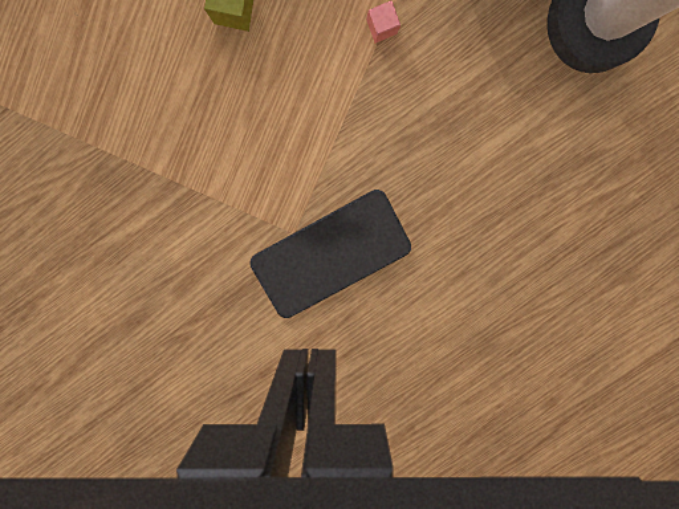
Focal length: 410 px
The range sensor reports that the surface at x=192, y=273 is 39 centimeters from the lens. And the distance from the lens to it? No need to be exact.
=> 39 centimeters, as you mentioned.
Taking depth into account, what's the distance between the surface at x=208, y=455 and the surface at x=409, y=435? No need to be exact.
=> 39 centimeters
